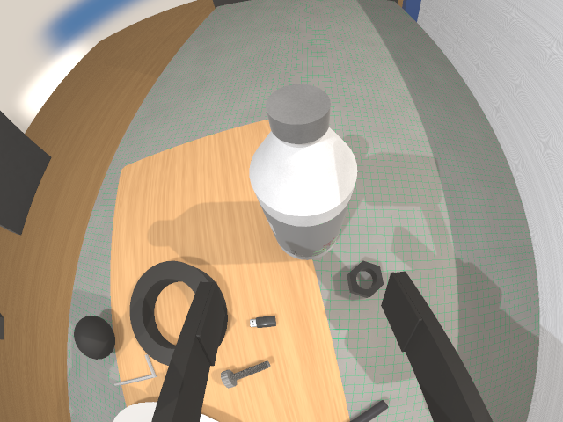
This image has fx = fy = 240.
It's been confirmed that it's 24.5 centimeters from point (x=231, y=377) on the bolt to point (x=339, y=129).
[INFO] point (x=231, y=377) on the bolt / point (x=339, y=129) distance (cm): 24.5
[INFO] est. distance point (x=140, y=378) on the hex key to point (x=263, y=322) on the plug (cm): 13.2
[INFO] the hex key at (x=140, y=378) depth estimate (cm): 14.6
